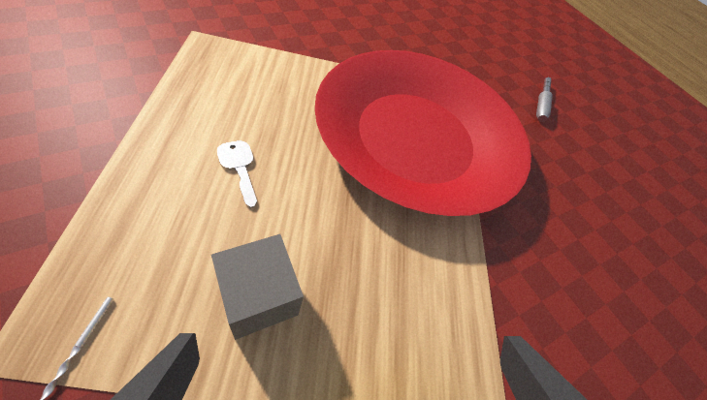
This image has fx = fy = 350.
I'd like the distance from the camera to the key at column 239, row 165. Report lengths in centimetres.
22.4 cm.

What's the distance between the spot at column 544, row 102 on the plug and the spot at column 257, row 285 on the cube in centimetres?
Around 30.3 cm.

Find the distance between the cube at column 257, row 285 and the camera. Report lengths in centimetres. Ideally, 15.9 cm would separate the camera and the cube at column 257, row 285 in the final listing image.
Close to 15.6 cm.

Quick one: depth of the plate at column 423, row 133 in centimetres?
Maybe 27.5 cm.

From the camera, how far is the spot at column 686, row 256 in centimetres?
I'd estimate 26.8 cm.

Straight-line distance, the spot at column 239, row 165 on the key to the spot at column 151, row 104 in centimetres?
Approximately 8.4 cm.

